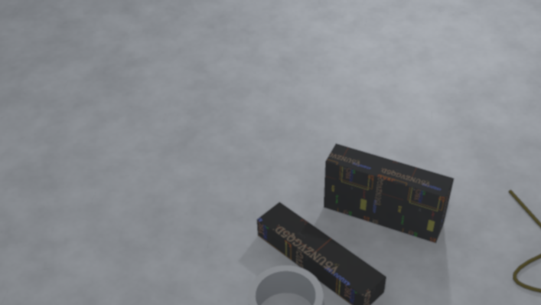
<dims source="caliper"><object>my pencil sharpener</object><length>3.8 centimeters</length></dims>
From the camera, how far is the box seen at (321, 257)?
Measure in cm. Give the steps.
True size ≈ 19.9 cm
Edges: (264, 213), (378, 298)
Size in the image = √((378 − 264)² + (298 − 213)²) = 142 px
Focal length ≈ 740 px
Distance from the camera = focal length × true size / size in the image = 740 × 19.9 / 142 = 103.7 cm
